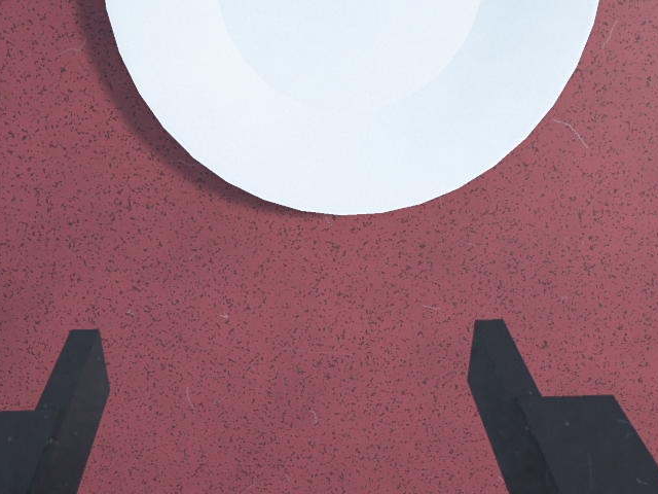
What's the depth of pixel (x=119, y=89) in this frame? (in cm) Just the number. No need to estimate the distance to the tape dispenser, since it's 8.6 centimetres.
31.7
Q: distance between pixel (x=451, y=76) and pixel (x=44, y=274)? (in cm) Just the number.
22.1
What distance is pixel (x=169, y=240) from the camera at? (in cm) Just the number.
33.9
